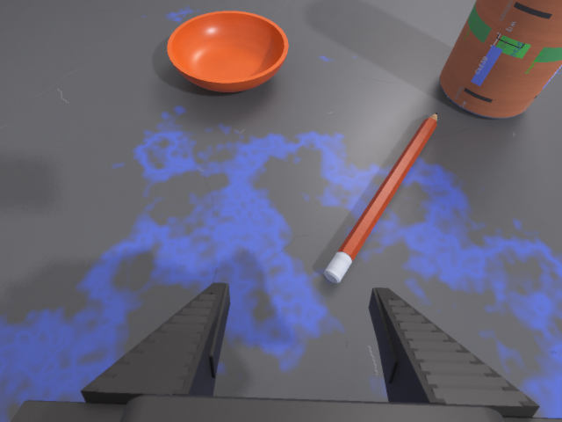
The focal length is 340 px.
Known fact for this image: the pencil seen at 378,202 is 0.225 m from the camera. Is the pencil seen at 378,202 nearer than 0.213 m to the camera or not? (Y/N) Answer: N
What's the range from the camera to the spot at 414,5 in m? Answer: 0.376 m
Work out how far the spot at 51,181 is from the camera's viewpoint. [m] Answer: 0.238 m
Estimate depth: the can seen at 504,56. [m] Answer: 0.239 m
